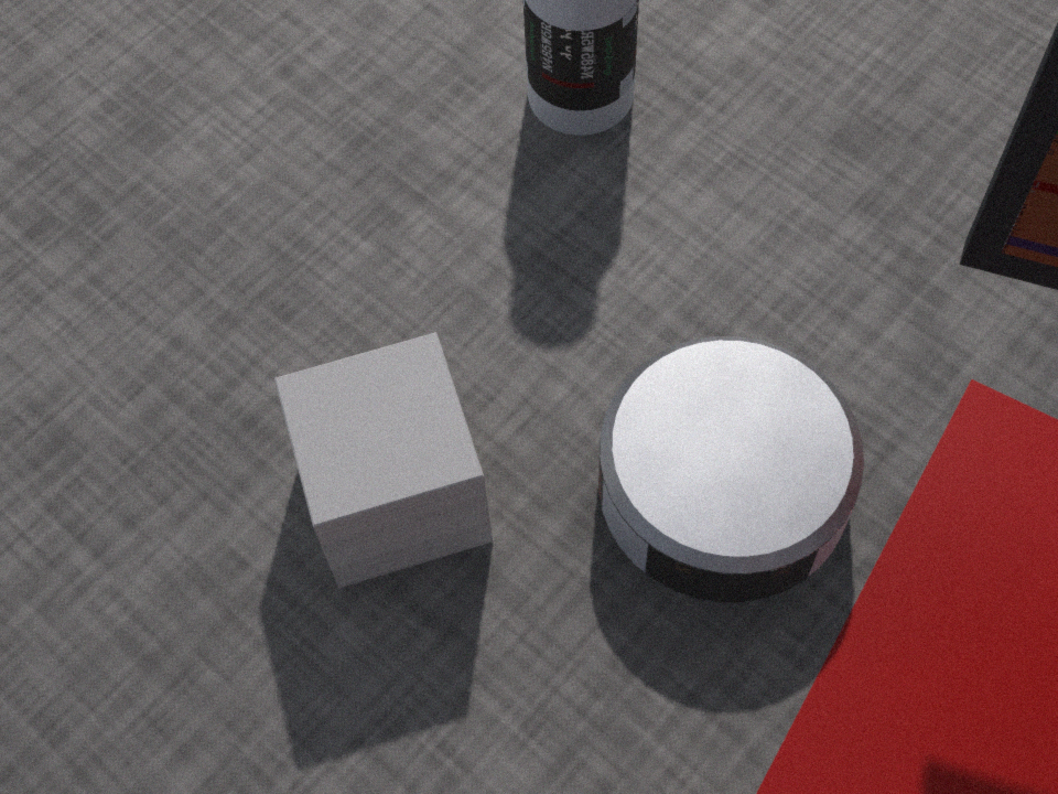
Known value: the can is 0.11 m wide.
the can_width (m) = 0.11
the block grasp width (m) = 0.07
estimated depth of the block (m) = 0.58
